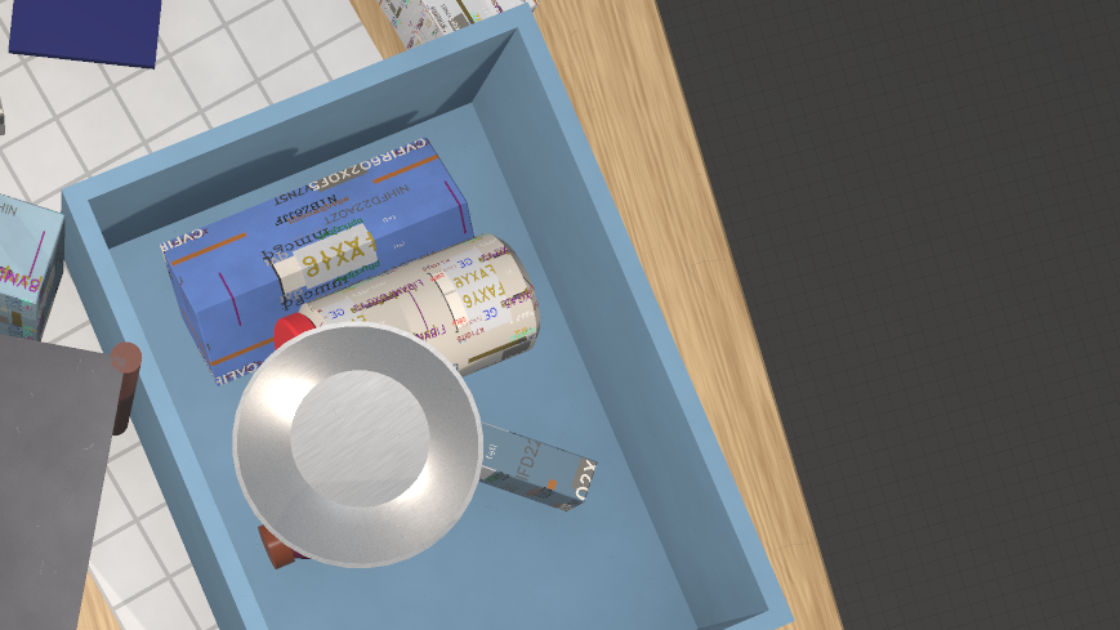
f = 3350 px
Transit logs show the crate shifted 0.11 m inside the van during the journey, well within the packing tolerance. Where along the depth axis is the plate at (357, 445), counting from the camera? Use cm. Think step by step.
Real size: about 15.1 cm
Edge pixels: (232, 445), (482, 445)
Size in the image = 482 - 232 = 250 px
Distance = focal length * real size / size in the image = 3350 * 15.1 / 250 = 202.3 cm
